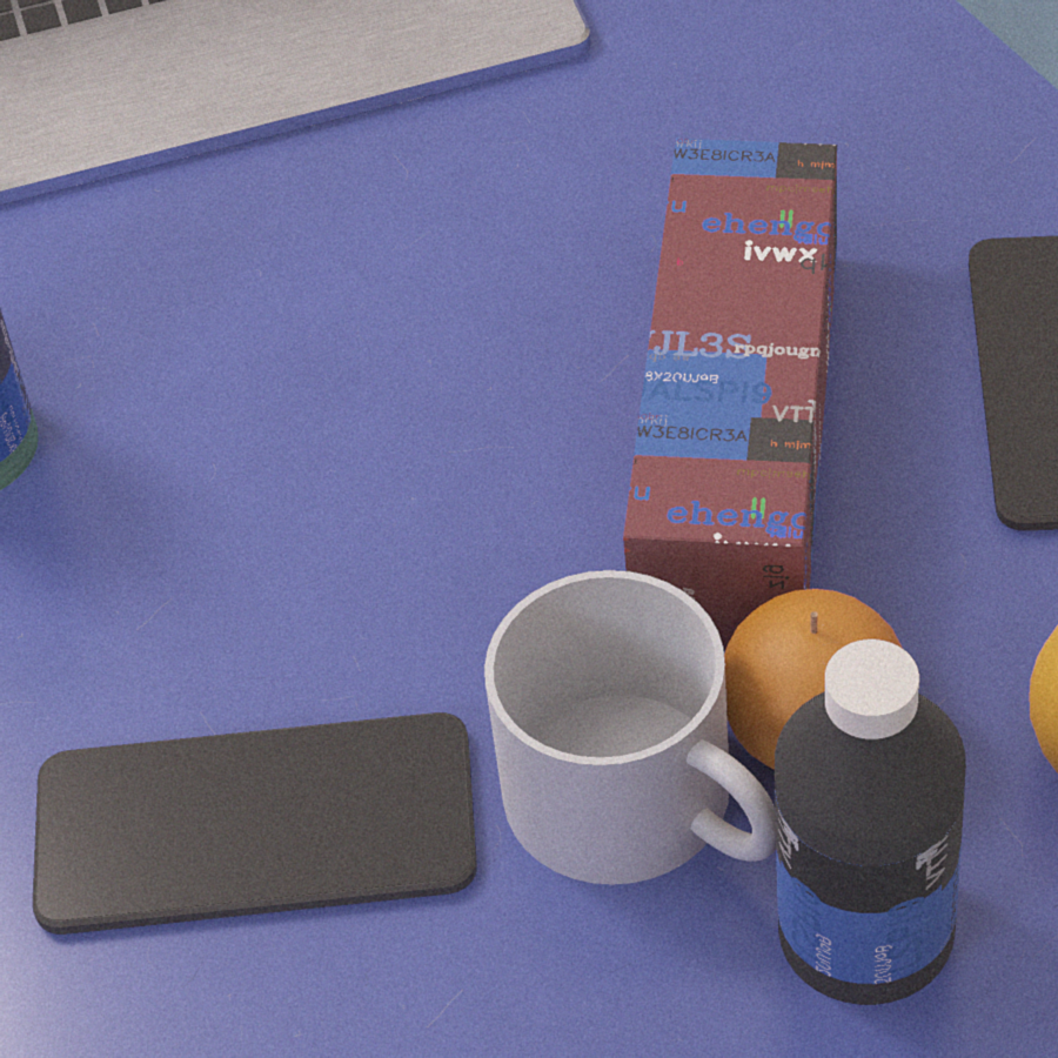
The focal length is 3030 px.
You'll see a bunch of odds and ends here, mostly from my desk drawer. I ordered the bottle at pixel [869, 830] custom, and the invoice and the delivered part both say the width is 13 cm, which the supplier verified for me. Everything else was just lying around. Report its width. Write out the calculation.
Real size: about 13.0 cm (given)
So the width is 13.0 cm.
